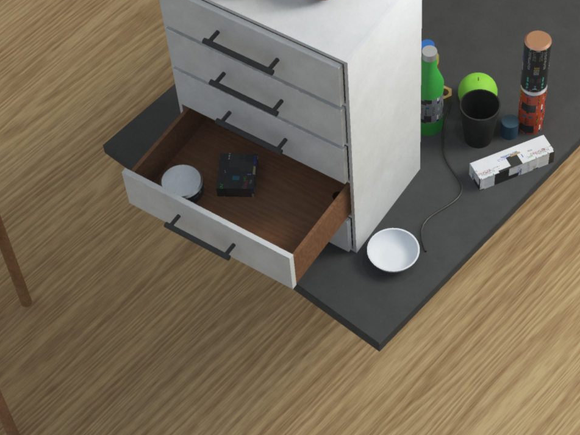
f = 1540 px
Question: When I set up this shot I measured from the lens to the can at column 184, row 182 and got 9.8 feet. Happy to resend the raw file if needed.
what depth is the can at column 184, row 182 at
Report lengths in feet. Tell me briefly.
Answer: 9.8 feet, as you mentioned.

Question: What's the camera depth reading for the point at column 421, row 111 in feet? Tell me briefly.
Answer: The depth is 10.4 feet.

